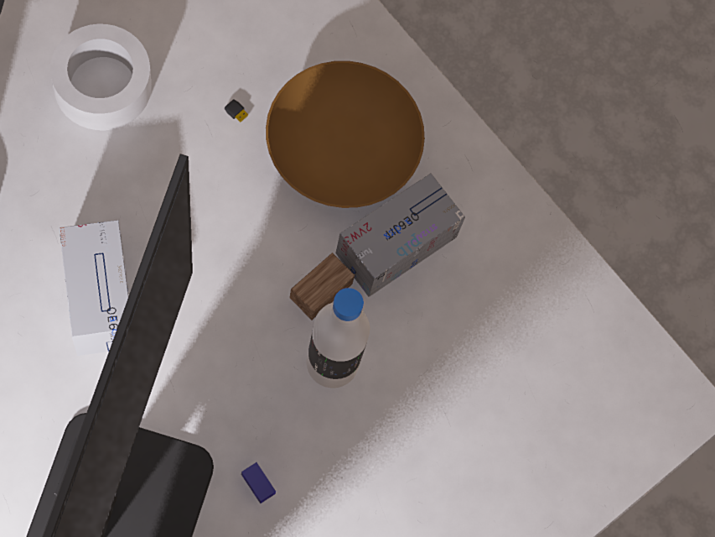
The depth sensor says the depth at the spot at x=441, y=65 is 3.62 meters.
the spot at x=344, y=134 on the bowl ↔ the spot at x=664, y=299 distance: 1.32 meters
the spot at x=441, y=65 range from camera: 3.62 meters
